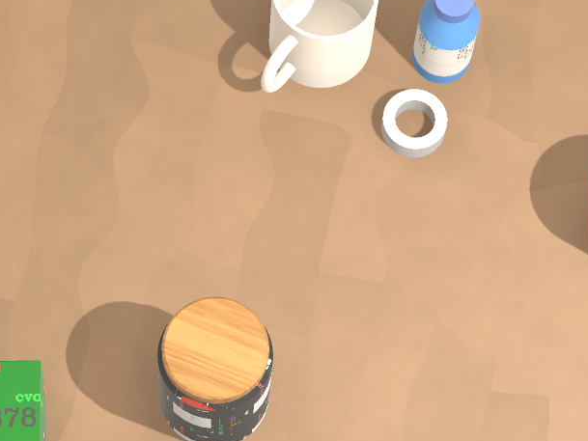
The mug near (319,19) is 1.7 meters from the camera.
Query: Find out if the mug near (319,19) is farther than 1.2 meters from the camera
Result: Yes
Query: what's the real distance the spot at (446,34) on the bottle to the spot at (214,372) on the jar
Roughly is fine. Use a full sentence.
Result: The distance from the spot at (446,34) on the bottle to the spot at (214,372) on the jar is 0.3 meters.
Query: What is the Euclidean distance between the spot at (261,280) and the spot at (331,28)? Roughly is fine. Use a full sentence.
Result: The spot at (261,280) and the spot at (331,28) are 0.2 meters apart.
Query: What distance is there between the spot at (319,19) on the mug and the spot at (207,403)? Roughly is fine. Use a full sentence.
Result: Measured point to point, the spot at (319,19) on the mug and the spot at (207,403) are 0.3 meters apart.
